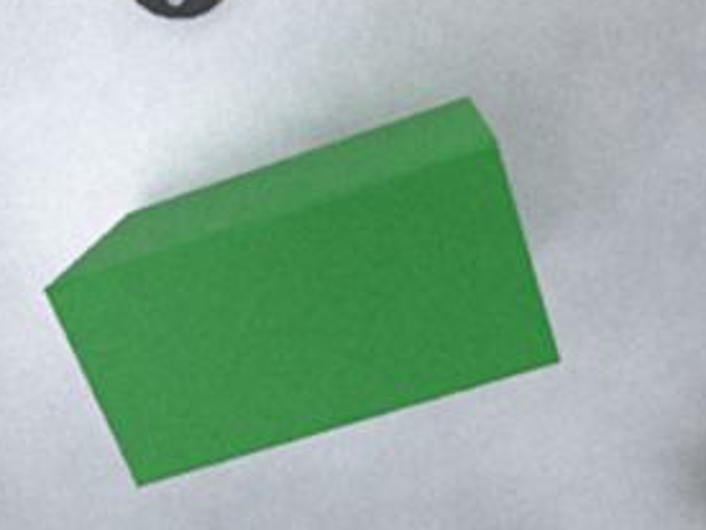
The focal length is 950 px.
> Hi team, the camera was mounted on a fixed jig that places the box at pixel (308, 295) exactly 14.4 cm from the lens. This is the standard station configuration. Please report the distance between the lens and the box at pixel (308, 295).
14.4 cm
